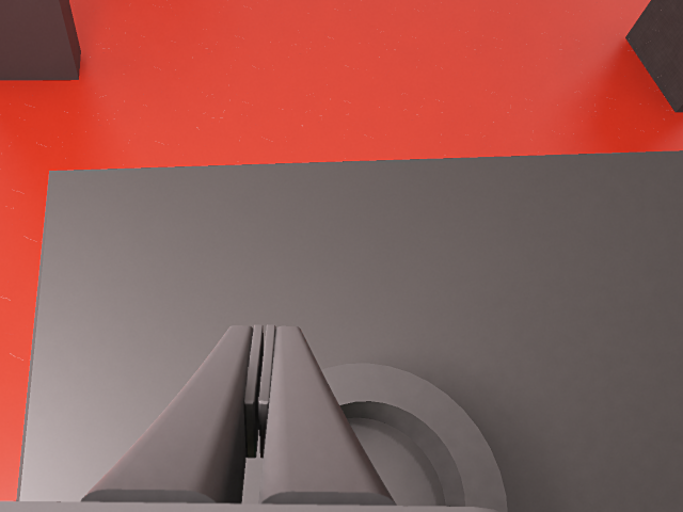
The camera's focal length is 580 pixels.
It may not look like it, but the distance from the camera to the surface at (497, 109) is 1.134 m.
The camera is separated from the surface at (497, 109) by 1.134 m.
